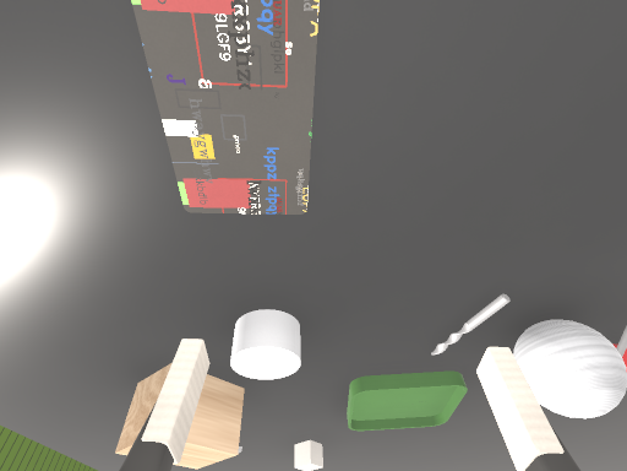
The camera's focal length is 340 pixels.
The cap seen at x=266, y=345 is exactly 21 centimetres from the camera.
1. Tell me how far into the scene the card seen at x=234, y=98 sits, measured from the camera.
That's 13.3 centimetres.
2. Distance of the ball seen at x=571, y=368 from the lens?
Depth: 21.2 centimetres.
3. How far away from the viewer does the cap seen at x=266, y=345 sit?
21 centimetres, going by the figure you gave.
